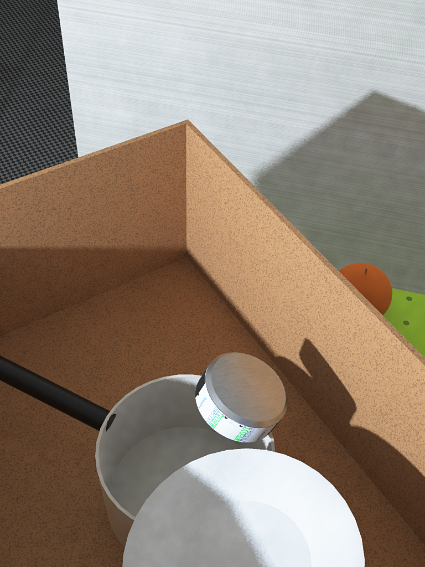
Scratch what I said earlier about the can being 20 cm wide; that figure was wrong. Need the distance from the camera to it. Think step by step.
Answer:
True size ≈ 8.2 cm
Edges: (205, 371), (276, 424)
Apparent size = √((276 - 205)² + (424 - 371)²) = 89 px
Focal length ≈ 760 px
Distance from the camera = focal length × true size / apparent size = 760 × 8.2 / 89 = 70.0 cm
